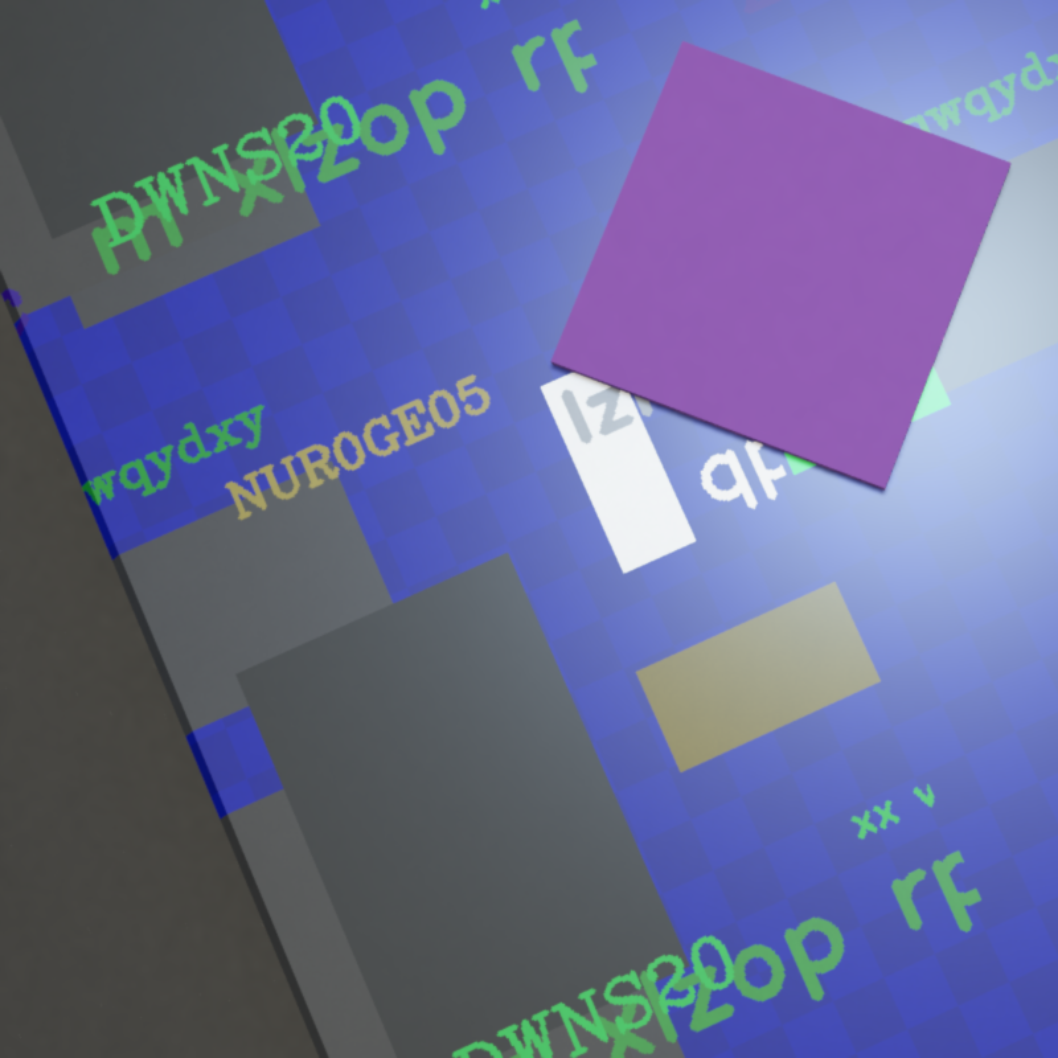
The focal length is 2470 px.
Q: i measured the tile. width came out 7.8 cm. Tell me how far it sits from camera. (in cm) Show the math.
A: Physical span = 7.8 cm (from the question)
Opposite edges: (617, 200), (947, 328)
Apparent span = sqrt((947 - 617)**2 + (328 - 200)**2) = 354 px
Distance from the camera = focal length * physical span / apparent span = 2470 * 7.8 / 354 = 54.4 cm
